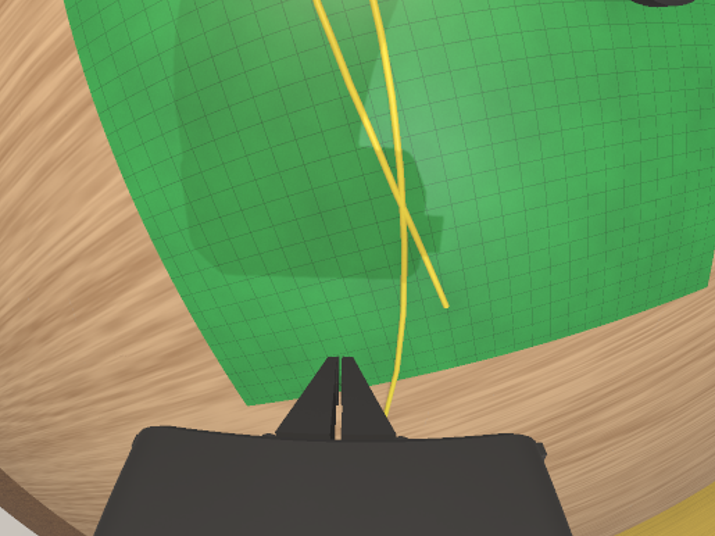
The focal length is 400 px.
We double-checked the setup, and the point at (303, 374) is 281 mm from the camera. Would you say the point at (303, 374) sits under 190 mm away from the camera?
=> No.
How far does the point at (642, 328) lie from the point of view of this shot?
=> 265 mm.
